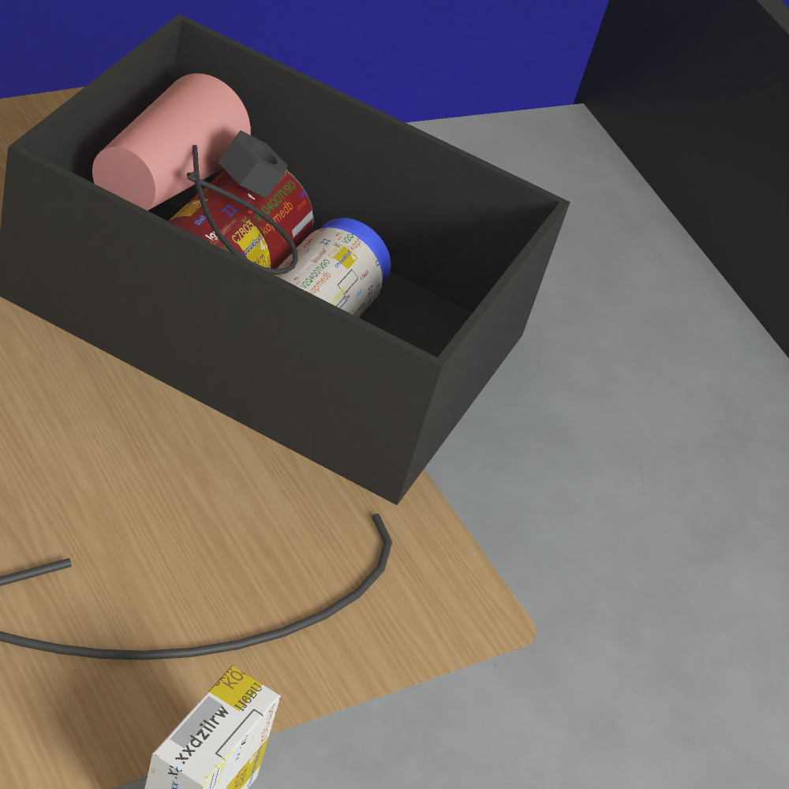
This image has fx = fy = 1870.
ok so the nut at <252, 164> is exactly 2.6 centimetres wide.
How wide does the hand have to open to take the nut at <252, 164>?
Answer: 2.6 centimetres
